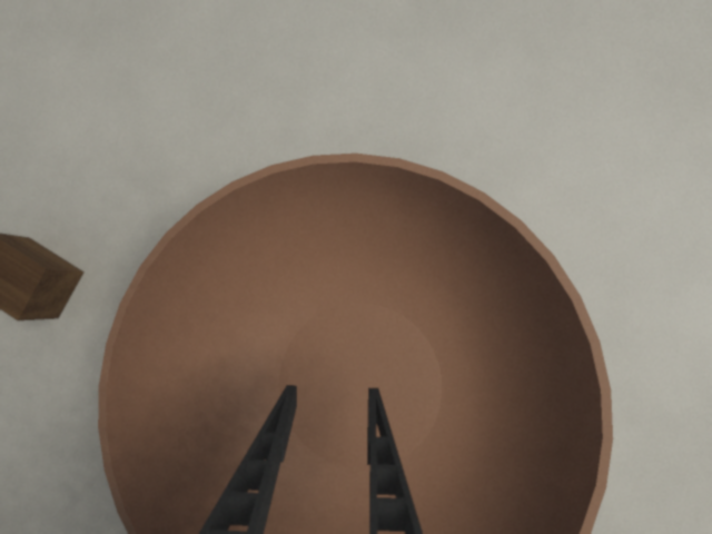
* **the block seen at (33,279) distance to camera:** 0.226 m
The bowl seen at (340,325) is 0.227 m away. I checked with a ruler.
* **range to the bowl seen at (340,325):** 0.227 m
